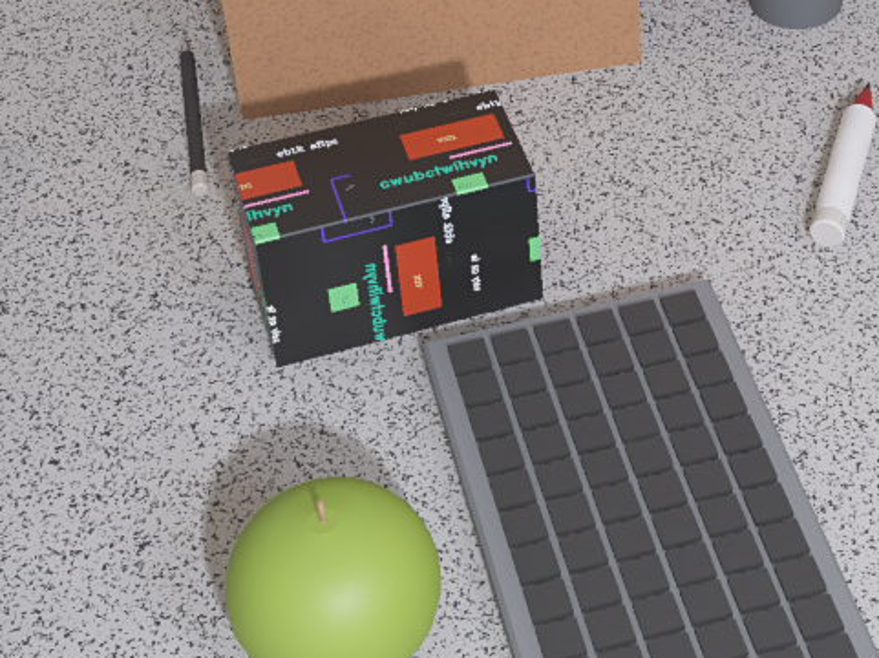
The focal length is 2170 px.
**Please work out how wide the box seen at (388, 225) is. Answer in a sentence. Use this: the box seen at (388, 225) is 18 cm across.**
The true width of the box seen at (388, 225) is 18 cm.

